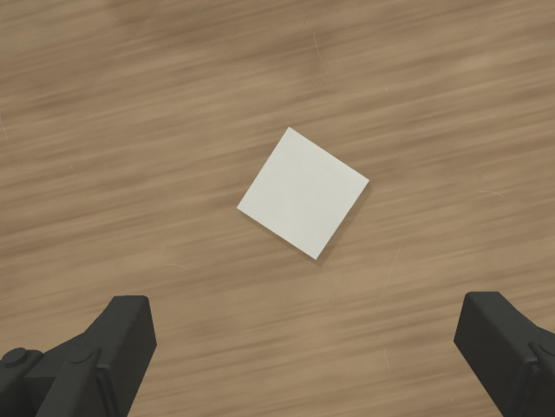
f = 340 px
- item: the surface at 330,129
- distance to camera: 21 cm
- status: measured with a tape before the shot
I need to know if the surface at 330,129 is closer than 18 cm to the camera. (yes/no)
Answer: No
